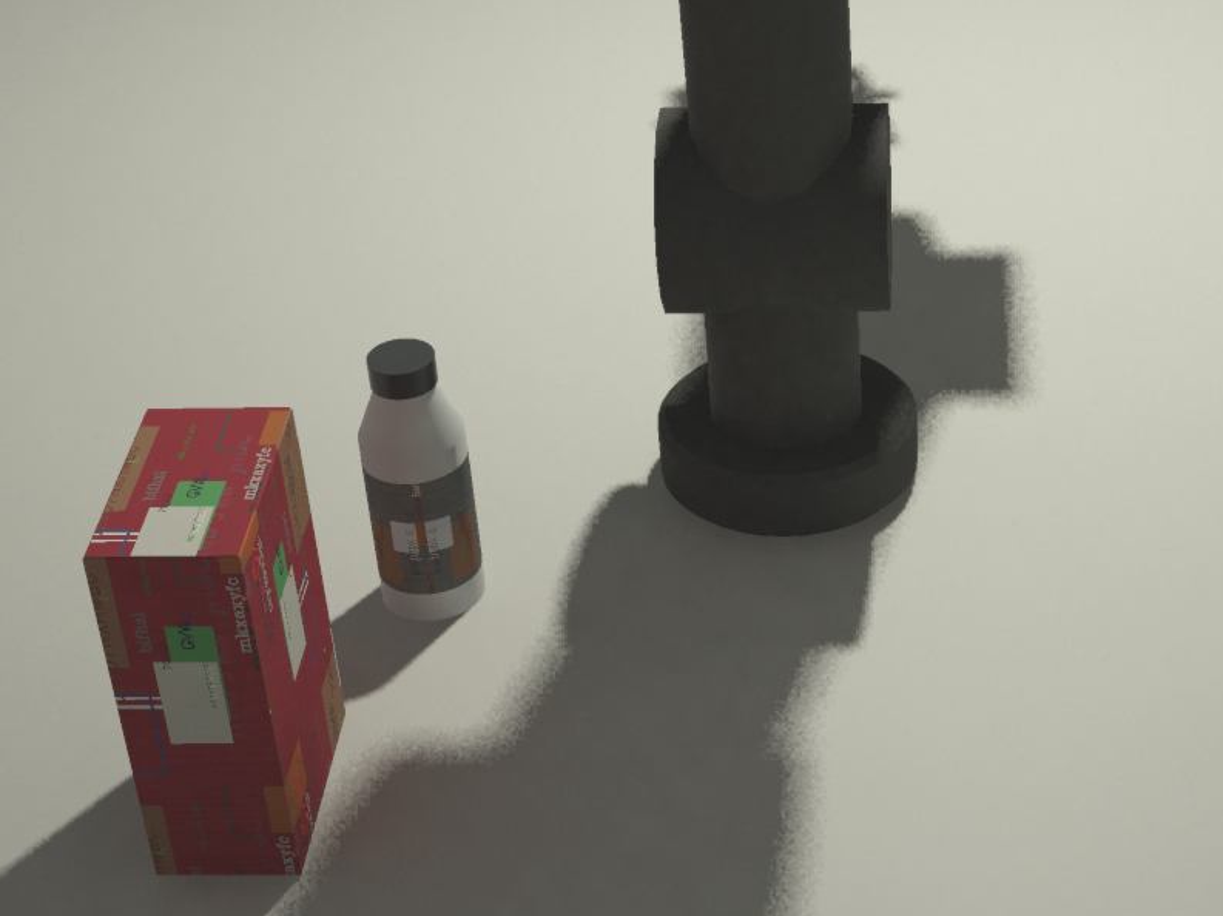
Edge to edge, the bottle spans 4.6 centimetres.
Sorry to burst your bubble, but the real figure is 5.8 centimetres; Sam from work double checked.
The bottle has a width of 5.8 centimetres.
